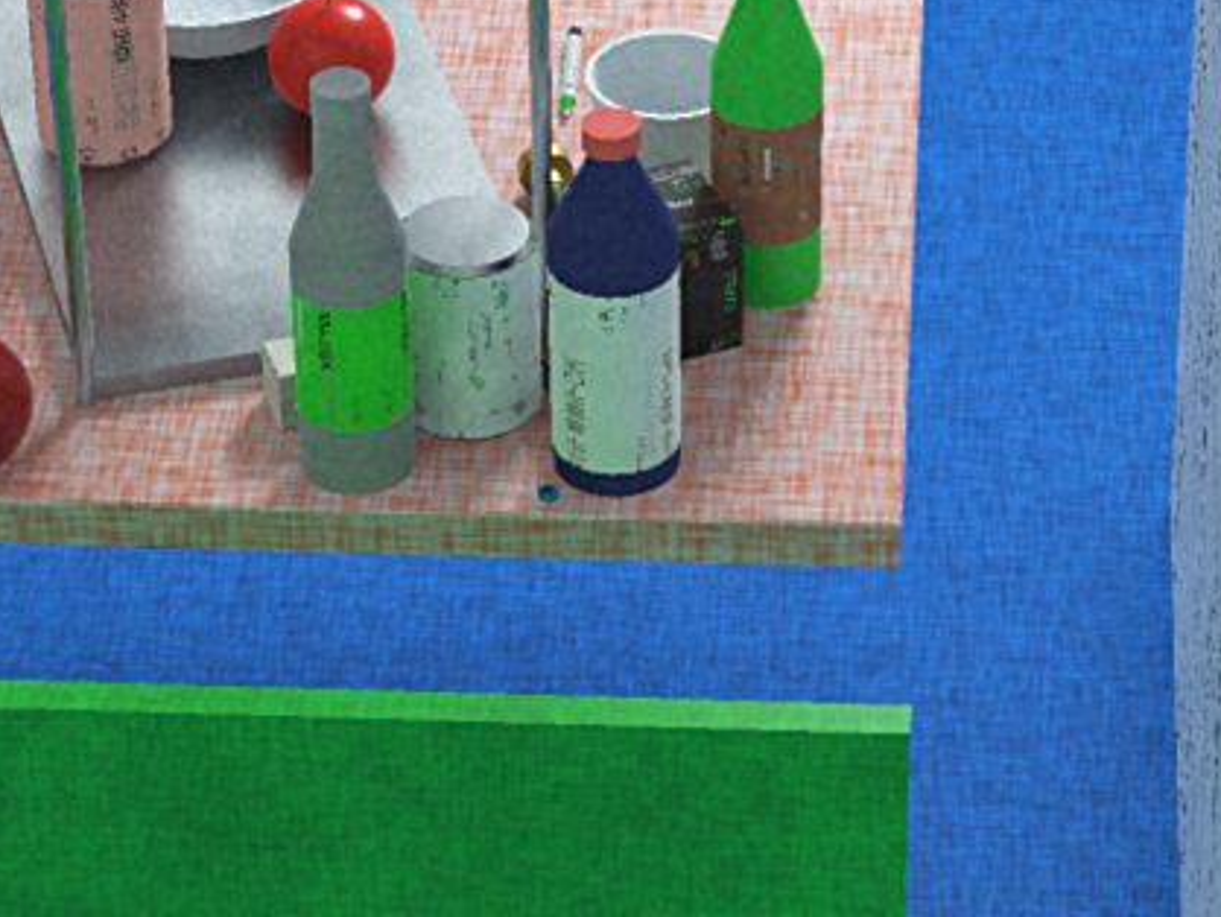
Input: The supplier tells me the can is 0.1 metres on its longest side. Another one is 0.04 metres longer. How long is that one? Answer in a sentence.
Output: That would be 0.14 metres.
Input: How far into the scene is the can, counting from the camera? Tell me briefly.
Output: Depth: 2.27 metres.
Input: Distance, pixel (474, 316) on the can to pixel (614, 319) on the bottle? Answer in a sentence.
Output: I get 0.07 metres.
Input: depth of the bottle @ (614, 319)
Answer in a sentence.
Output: The camera is 2.23 metres from the bottle @ (614, 319).
